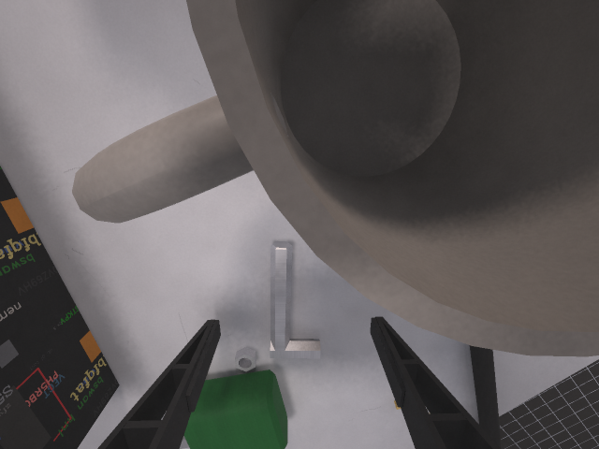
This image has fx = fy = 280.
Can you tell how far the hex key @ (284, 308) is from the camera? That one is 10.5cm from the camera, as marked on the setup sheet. 10.5cm.
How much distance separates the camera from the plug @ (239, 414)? 10.8cm.
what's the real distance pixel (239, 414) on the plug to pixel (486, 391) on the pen 10.5cm.
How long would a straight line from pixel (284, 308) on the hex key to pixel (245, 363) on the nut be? 3.6cm.
